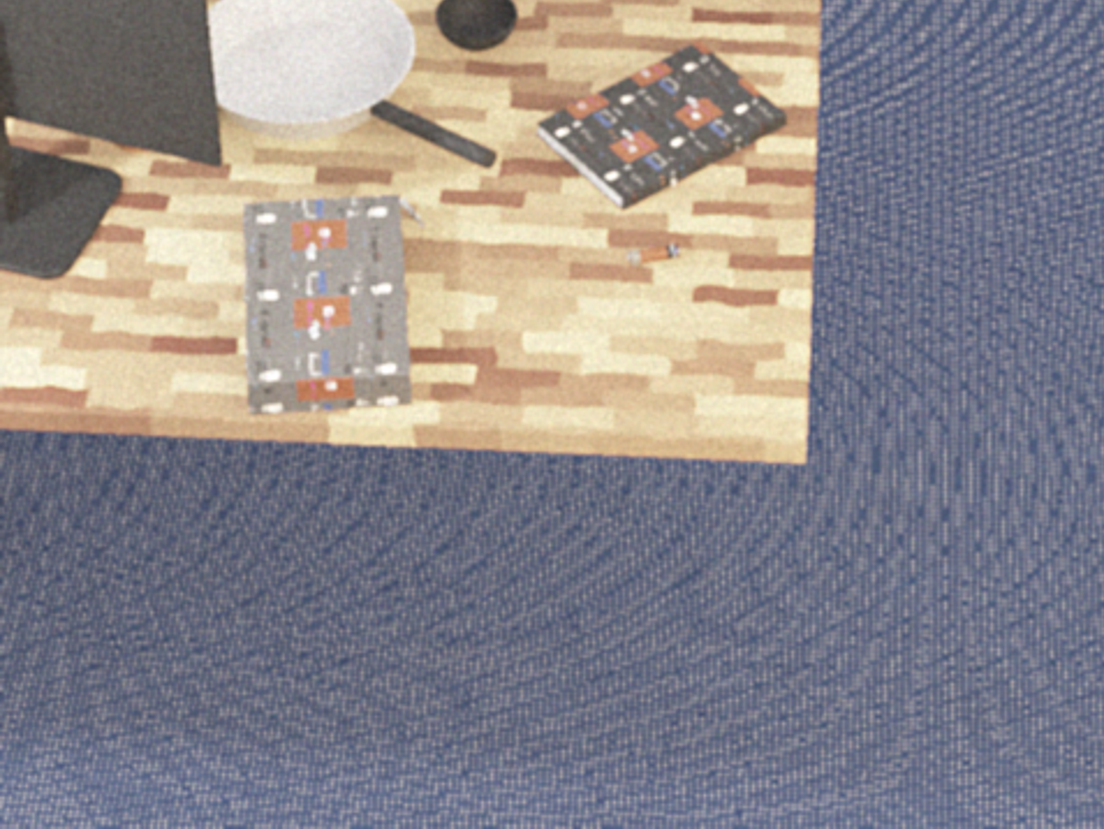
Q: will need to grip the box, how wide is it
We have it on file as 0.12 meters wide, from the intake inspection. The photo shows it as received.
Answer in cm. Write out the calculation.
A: Real span = 12.0 cm (given)
There's nothing to calculate: the width is 12.0 cm.
